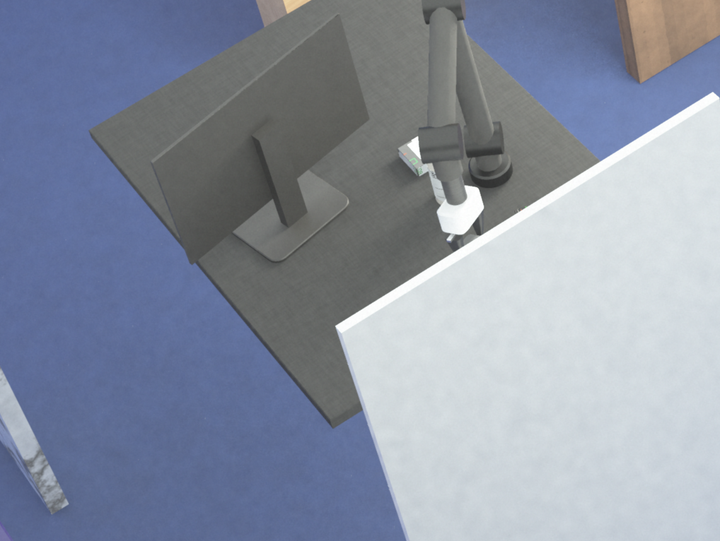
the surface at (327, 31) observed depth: 511 cm
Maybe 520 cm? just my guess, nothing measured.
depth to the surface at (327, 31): 511 cm
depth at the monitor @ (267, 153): 512 cm
